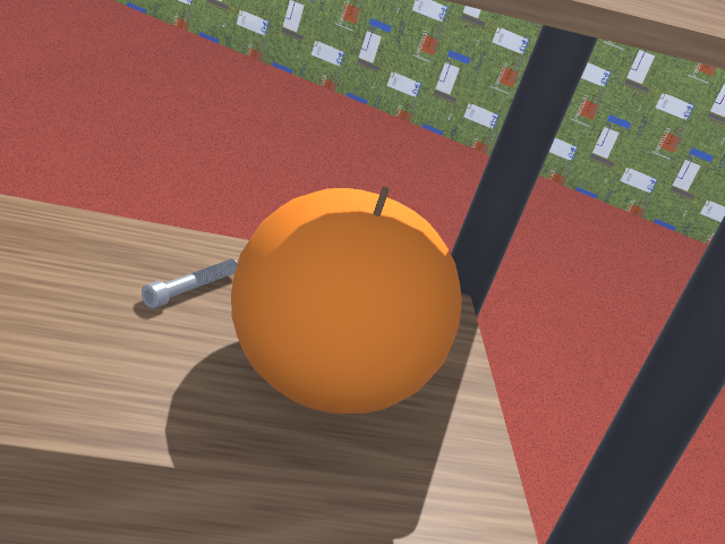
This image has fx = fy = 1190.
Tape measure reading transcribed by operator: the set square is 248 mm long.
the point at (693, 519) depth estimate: 2470 mm.
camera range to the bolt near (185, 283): 445 mm.
